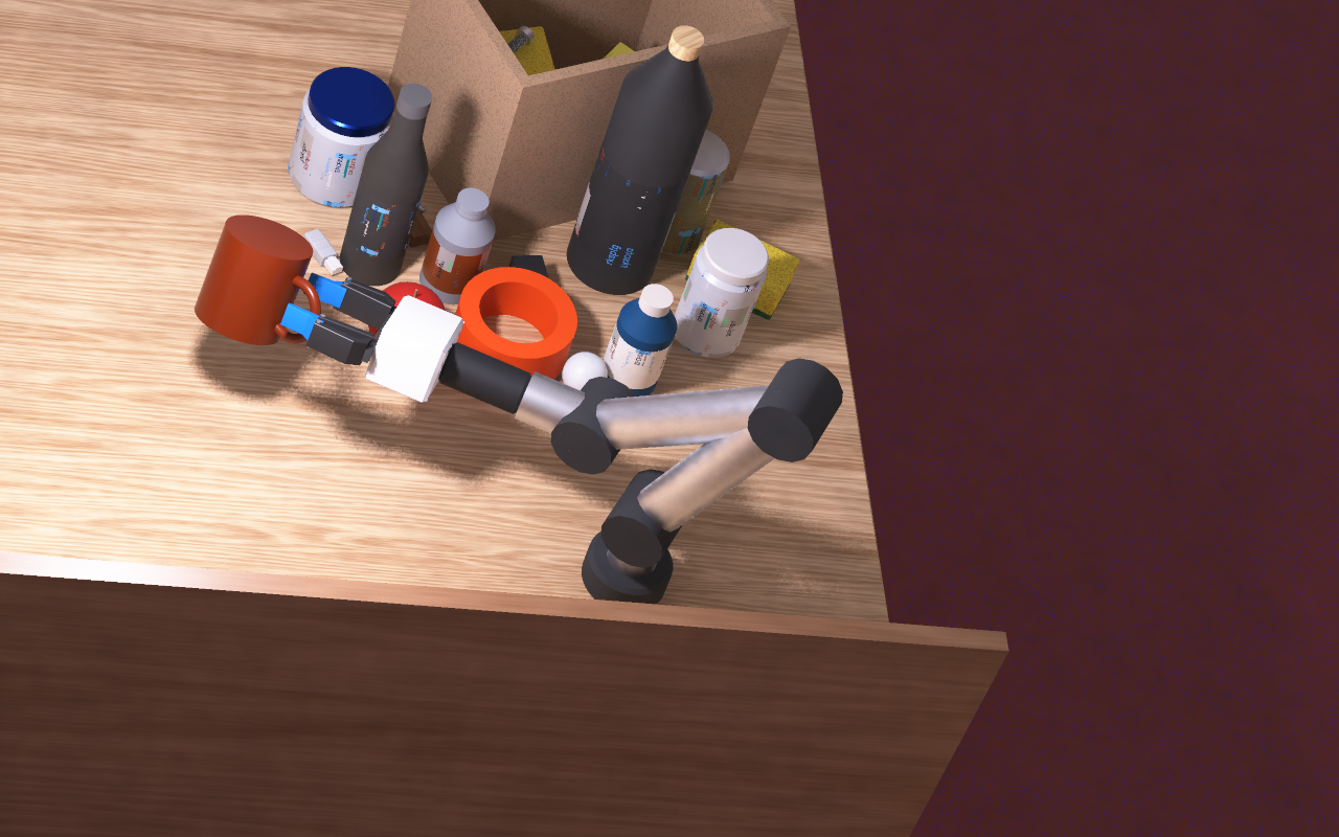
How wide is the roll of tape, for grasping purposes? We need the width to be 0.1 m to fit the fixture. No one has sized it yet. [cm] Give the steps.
Depth ≈ 339.6 cm
Edges: (462, 291), (571, 341)
Apparent span = √((571 - 462)² + (341 - 291)²) = 120 px
Focal length ≈ 3610 px
Physical span = depth × apparent span / focal length = 339.6 × 120 / 3610 = 11.3 cm
